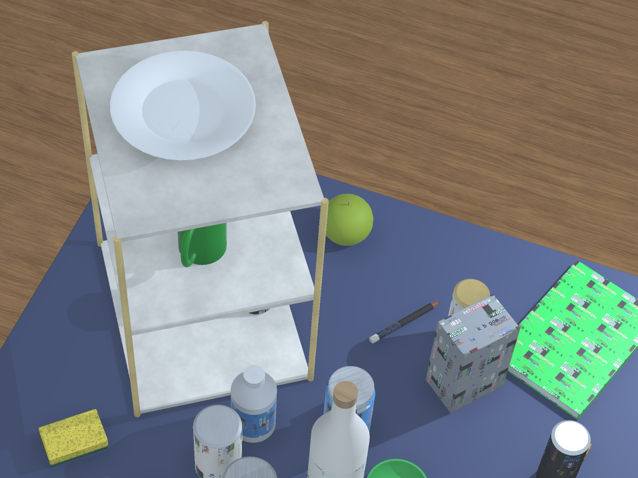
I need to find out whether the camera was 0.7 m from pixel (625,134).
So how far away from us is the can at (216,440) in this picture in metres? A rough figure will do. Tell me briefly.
About 1.9 m from the camera.
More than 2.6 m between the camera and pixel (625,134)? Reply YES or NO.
YES
